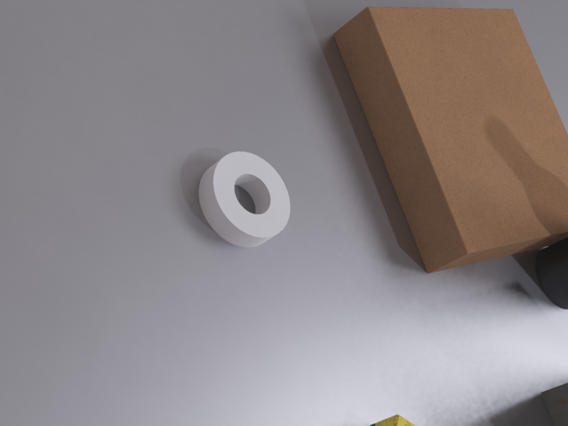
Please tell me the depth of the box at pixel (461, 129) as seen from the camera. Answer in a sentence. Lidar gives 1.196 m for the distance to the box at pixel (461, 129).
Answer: The depth is 1.196 m.
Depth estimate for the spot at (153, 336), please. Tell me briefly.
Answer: 0.928 m.
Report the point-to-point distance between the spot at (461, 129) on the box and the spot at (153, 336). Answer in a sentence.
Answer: I get 0.44 m.
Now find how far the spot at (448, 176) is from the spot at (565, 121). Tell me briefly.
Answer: 0.351 m
